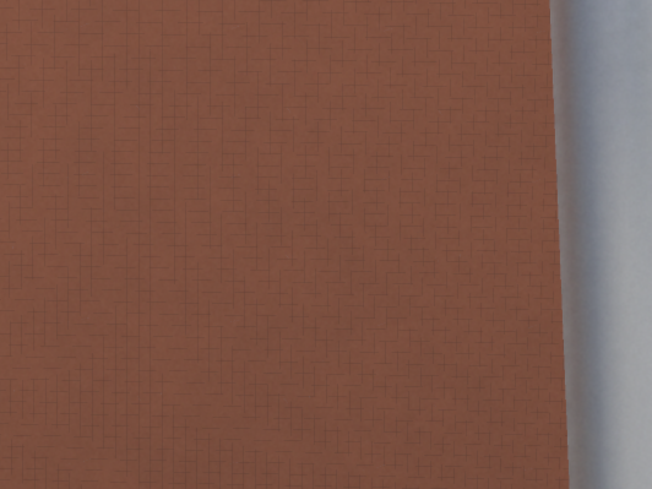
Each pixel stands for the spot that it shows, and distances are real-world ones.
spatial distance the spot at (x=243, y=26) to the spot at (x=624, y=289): 2698 mm.
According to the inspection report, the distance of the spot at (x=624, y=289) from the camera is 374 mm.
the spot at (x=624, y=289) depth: 374 mm.
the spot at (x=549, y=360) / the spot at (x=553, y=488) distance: 141 mm.
